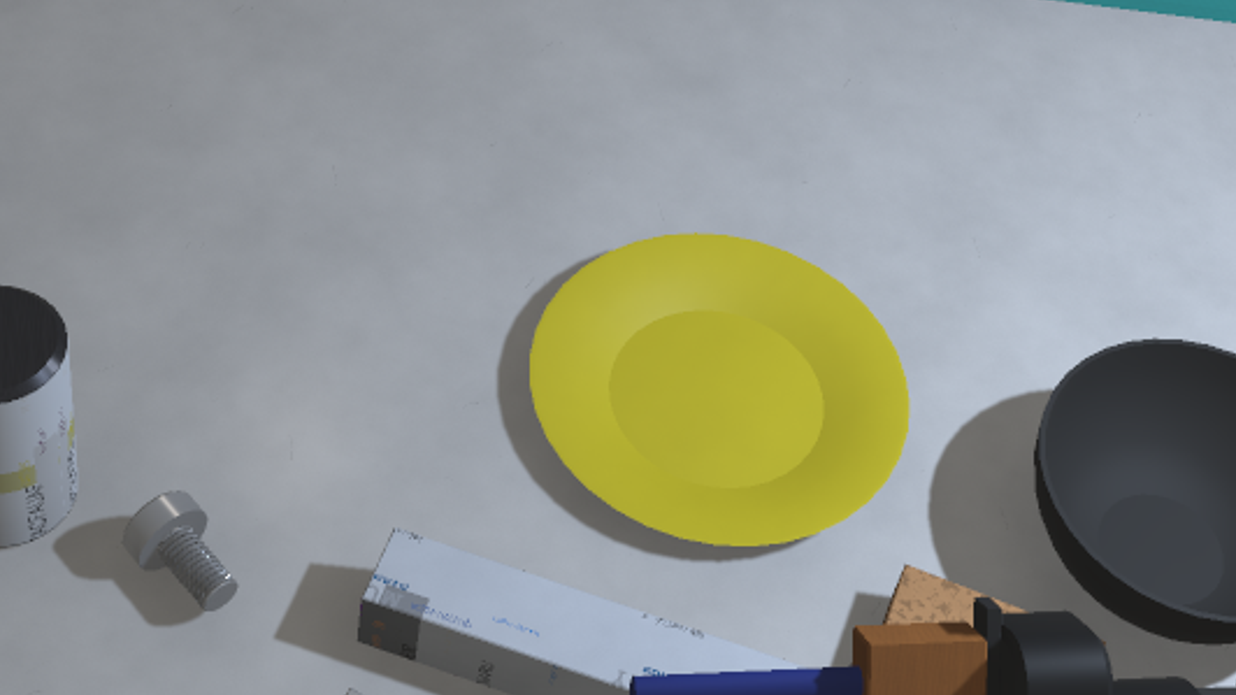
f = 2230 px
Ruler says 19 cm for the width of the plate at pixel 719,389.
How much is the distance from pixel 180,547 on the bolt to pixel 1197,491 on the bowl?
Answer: I get 50 cm.
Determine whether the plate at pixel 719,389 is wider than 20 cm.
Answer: no
